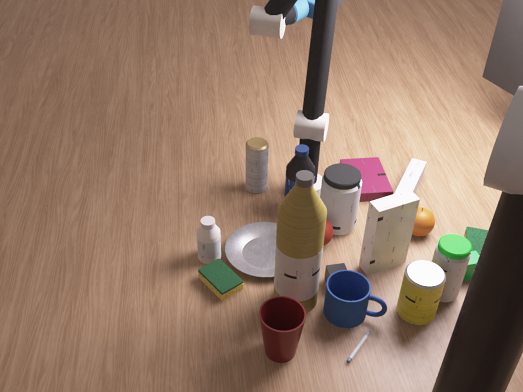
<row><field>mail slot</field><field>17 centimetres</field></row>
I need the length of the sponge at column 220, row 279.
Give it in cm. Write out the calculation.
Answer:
Distance from the camera ≈ 130.3 cm
Edge pixels: (206, 264), (235, 293)
Span in the image = √((235 − 206)² + (293 − 264)²) = 41 px
Focal length ≈ 640 px
True span = distance from the camera × span in the image / focal length = 130.3 × 41 / 640 = 8.3 cm
